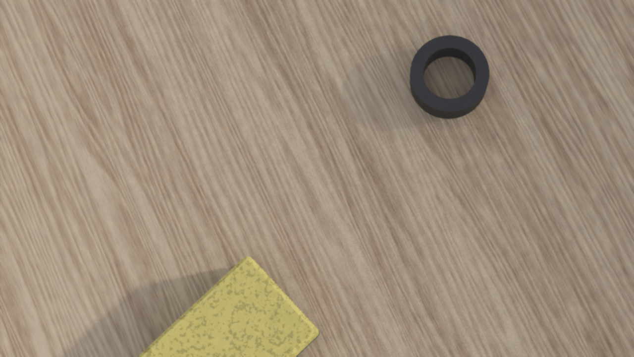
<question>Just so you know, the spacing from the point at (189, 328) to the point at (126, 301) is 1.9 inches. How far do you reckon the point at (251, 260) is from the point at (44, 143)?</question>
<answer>It comes to 5.2 inches.</answer>
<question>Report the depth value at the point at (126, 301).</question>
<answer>Depth: 22.2 inches.</answer>
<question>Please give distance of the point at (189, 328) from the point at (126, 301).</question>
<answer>It's 1.9 inches.</answer>
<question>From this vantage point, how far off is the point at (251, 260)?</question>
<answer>21.2 inches from the camera.</answer>
